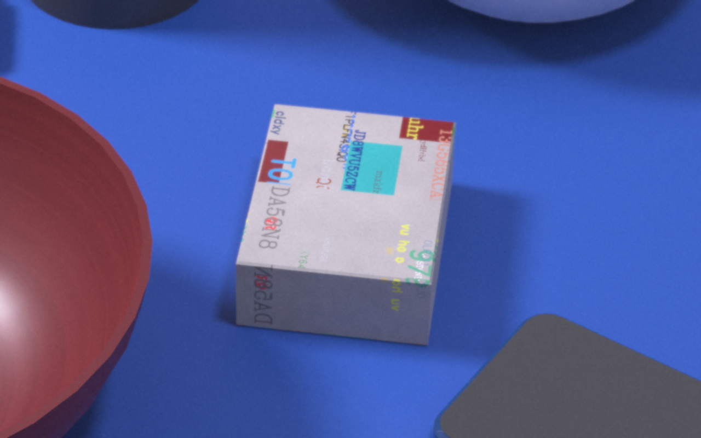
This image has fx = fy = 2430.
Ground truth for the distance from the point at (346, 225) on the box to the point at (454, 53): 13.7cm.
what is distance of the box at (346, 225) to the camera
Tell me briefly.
77.6cm from the camera.
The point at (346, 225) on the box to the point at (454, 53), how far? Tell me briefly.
It comes to 13.7cm.
